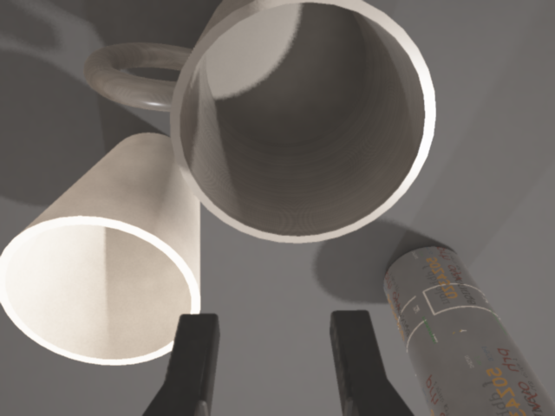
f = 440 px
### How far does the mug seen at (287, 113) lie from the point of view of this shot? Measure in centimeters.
22.6 cm.

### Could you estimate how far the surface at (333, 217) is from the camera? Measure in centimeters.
16.7 cm.

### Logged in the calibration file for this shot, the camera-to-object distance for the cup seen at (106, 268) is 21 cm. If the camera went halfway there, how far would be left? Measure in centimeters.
10.5 cm.

